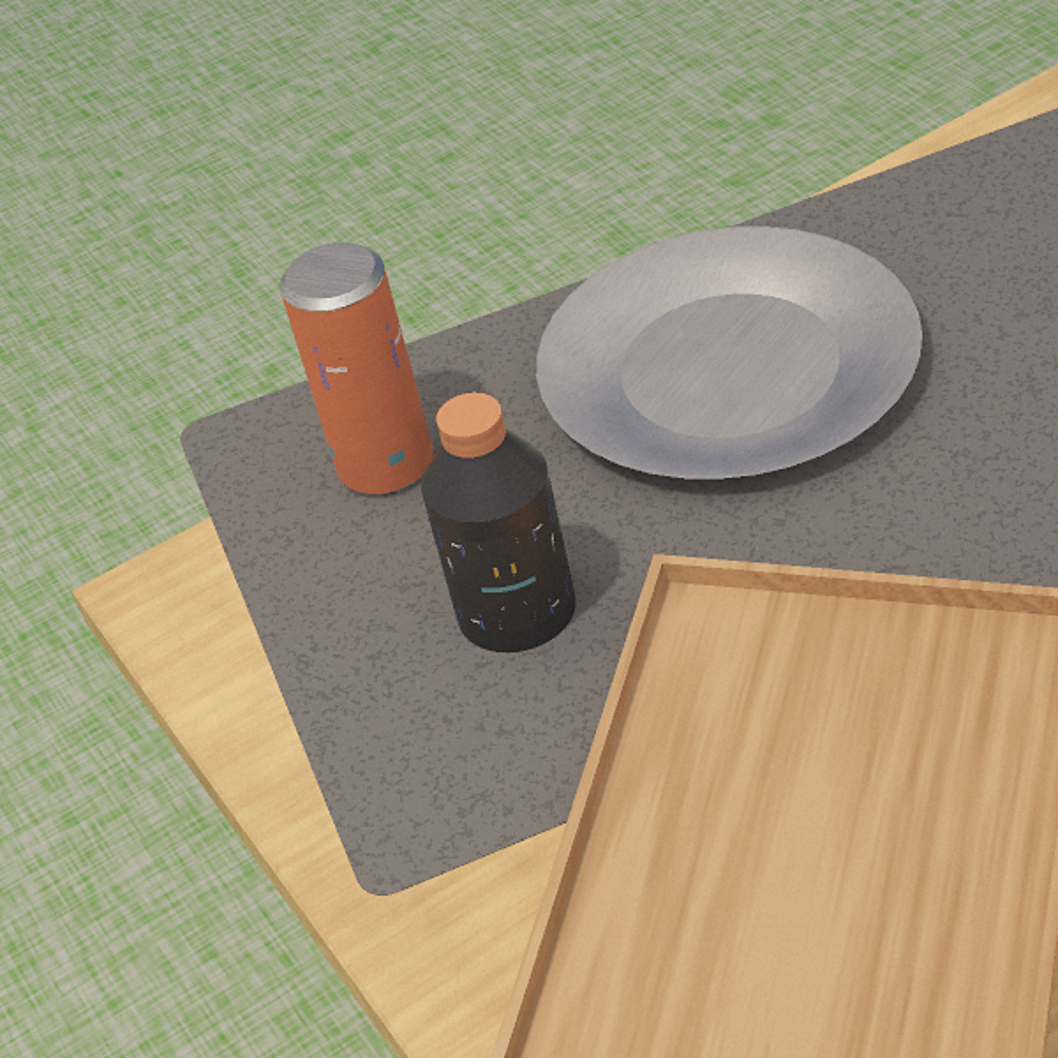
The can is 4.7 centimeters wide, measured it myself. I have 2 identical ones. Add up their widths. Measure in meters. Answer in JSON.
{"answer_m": 0.094}
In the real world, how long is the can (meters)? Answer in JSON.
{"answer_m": 0.129}
